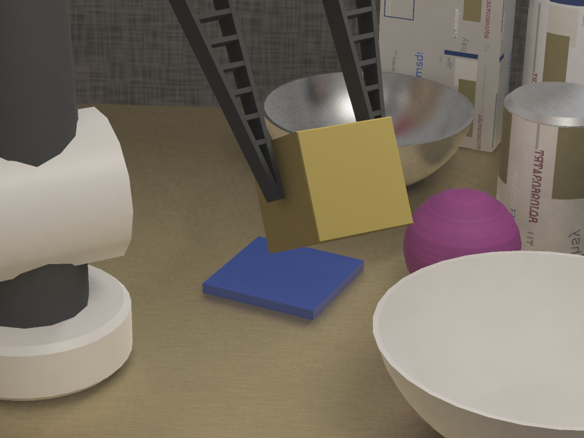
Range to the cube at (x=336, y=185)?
I'd estimate 0.503 m.
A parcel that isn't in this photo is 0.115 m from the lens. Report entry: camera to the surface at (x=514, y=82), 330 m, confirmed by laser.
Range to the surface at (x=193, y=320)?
0.941 m, roughly.
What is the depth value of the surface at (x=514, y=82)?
330 m can't be right. It looks like about 1.558 m.
